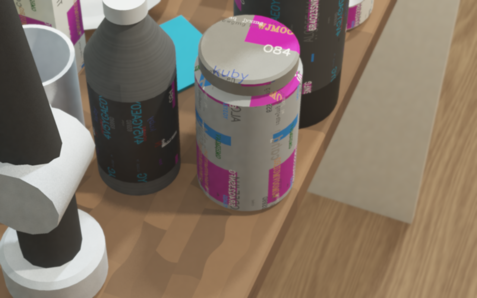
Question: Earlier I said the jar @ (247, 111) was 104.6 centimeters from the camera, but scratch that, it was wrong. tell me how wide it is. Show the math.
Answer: Depth ≈ 74.7 cm
Edge pixels: (195, 113), (299, 113)
Size in pixels = 299 - 195 = 104 px
Focal length ≈ 1060 px
Real size = depth · size in pixels / focal length = 74.7 · 104 / 1060 = 7.3 cm
